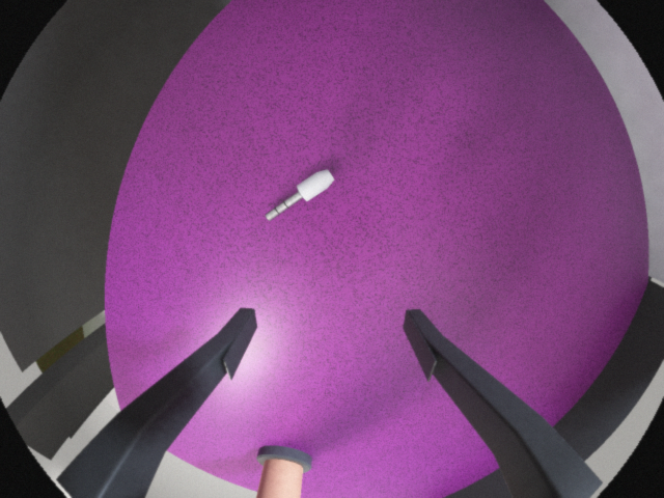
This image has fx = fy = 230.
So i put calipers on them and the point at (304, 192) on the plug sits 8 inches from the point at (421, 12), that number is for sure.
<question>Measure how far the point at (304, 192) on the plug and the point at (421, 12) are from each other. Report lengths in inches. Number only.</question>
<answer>8</answer>
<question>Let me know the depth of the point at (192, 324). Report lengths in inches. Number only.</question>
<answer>7.5</answer>
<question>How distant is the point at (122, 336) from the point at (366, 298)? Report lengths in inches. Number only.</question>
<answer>13.2</answer>
